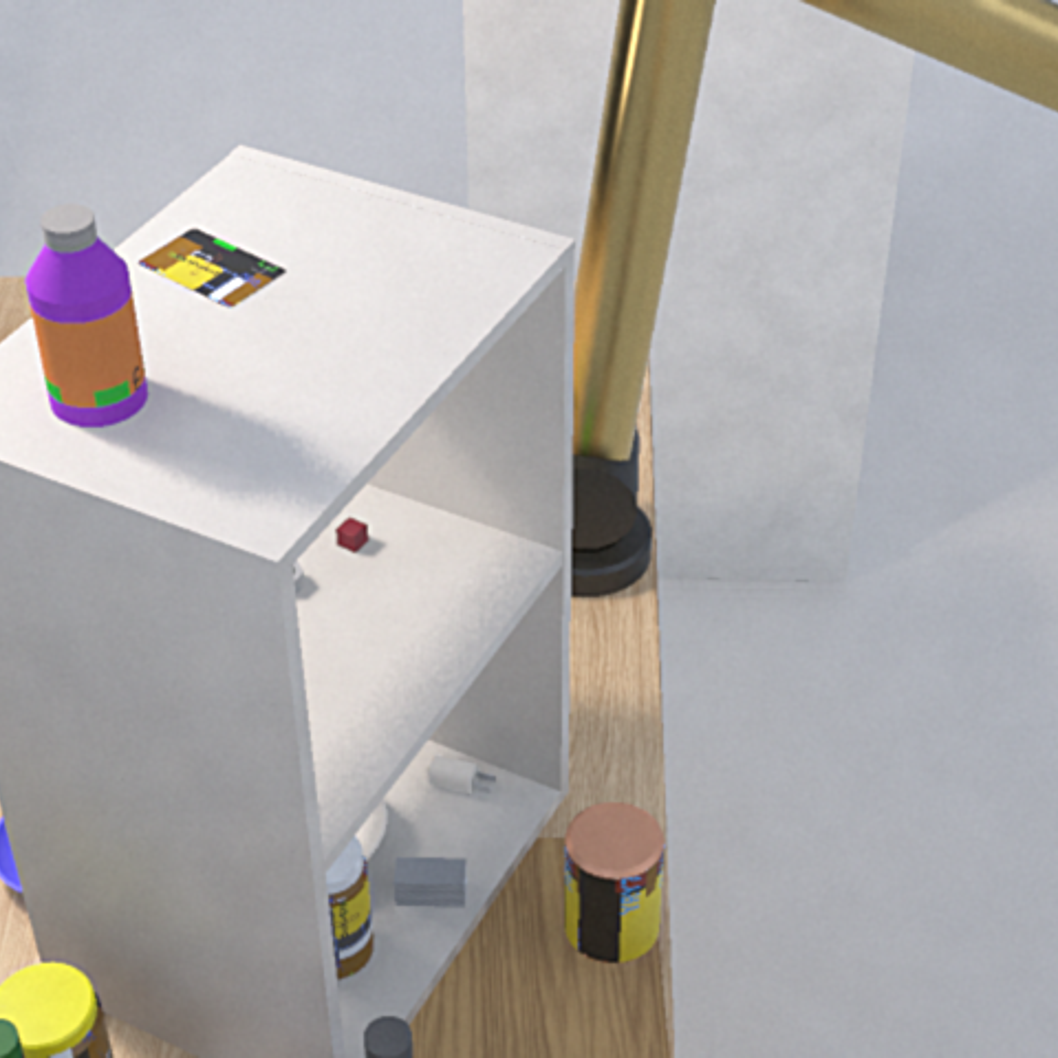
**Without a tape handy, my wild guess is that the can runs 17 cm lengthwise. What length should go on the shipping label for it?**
approx. 12 cm

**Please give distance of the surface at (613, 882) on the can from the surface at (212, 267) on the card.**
approx. 54 cm

